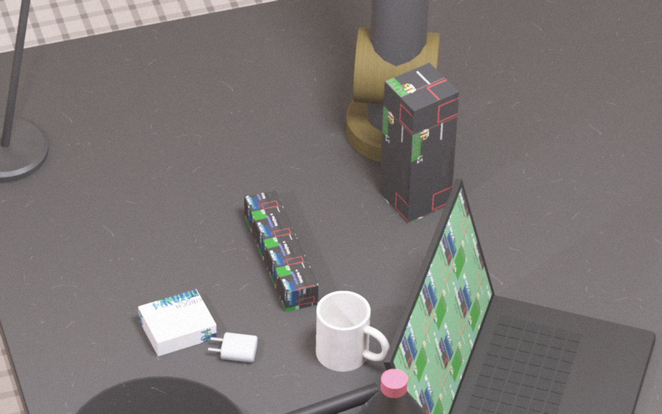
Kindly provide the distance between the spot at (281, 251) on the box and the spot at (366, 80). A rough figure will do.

Looks like 0.3 meters.

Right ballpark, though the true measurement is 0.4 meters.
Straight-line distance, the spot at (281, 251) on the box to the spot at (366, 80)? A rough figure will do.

0.4 meters

